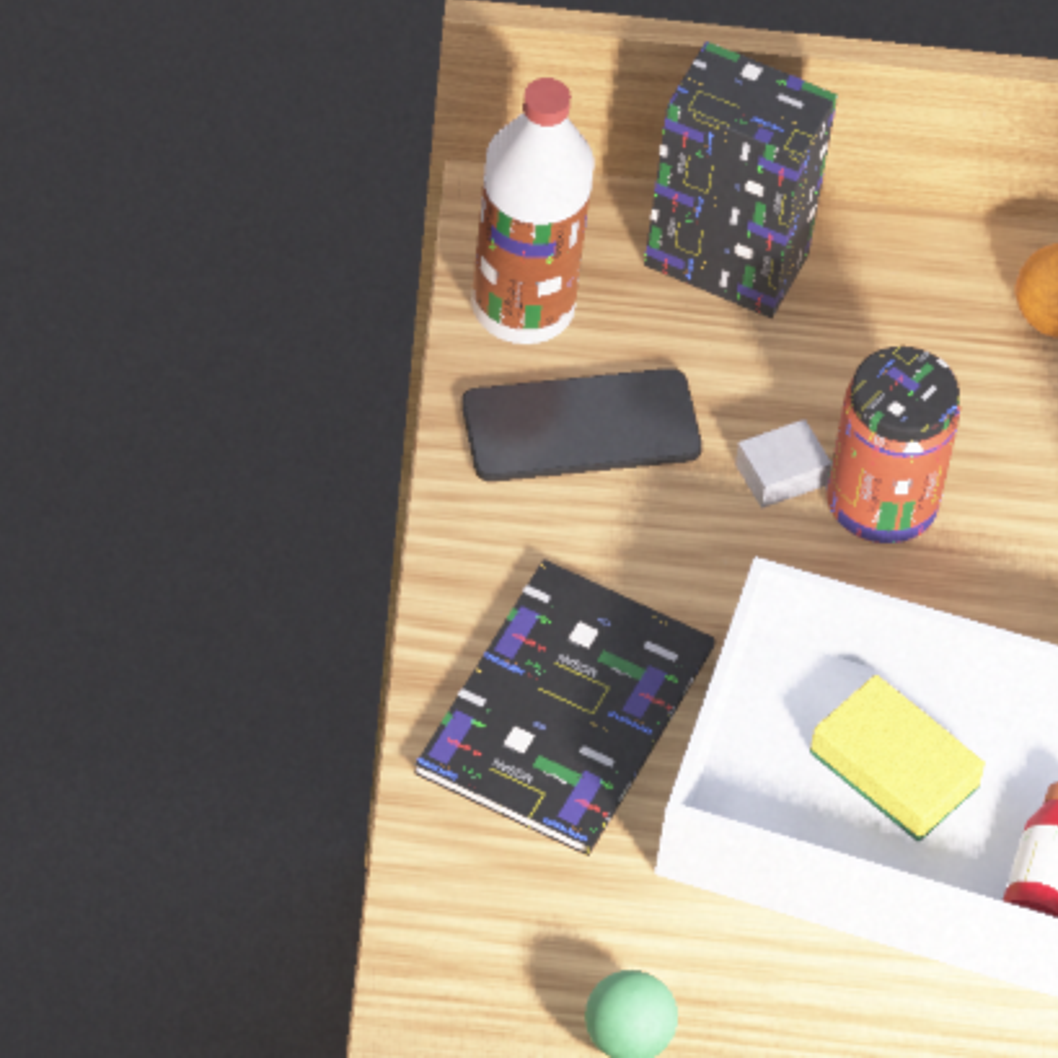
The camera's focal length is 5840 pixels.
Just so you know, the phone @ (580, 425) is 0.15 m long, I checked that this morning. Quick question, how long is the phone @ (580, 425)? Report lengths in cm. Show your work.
Actual size ≈ 15.0 cm, as given
Answer: 15.0 cm
